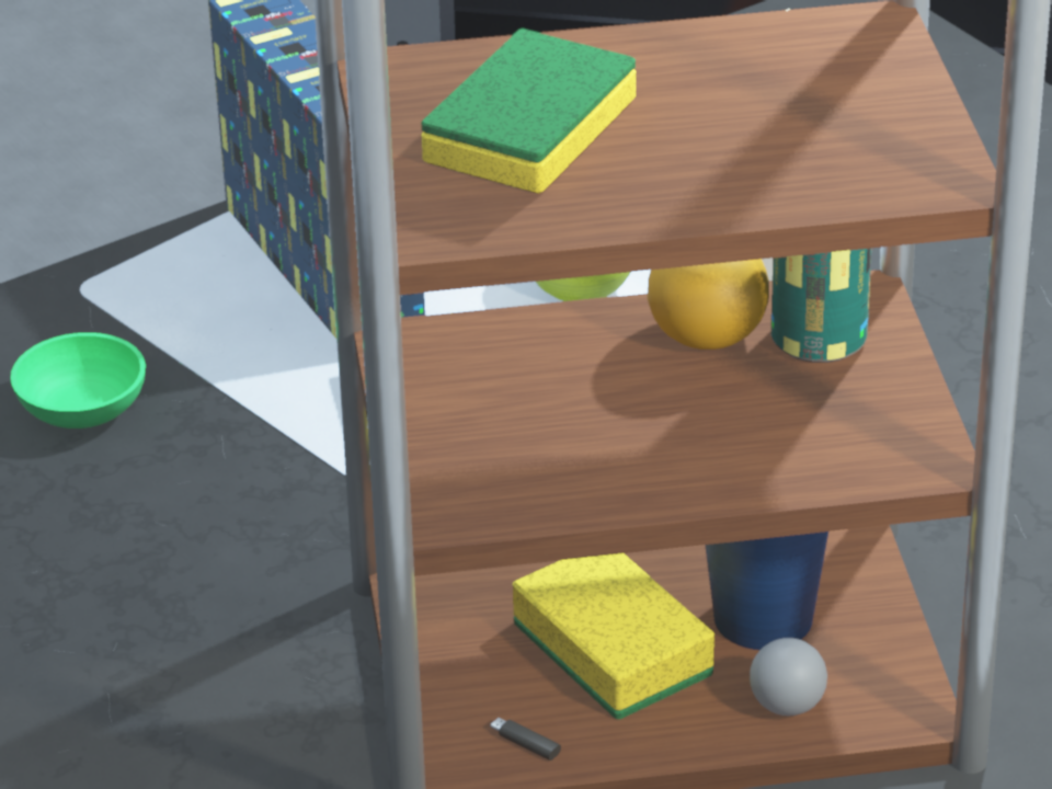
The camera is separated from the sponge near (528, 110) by 1.64 m.
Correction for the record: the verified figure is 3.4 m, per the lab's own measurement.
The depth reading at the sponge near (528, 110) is 3.4 m.
